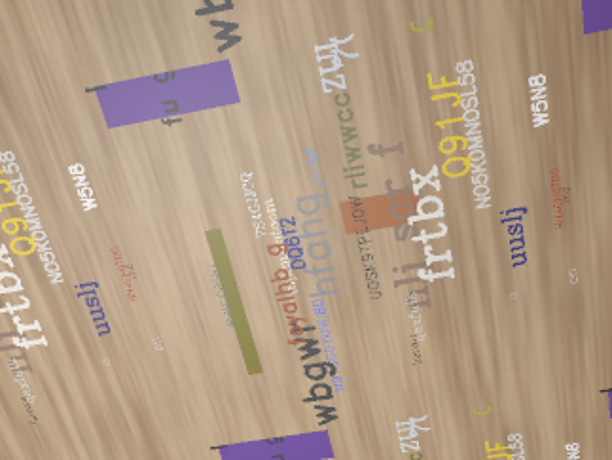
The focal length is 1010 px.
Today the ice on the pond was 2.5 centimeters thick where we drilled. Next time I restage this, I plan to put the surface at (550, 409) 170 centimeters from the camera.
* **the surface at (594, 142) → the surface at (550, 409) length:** 15 centimeters
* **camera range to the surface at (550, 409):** 52 centimeters
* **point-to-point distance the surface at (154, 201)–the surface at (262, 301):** 7 centimeters
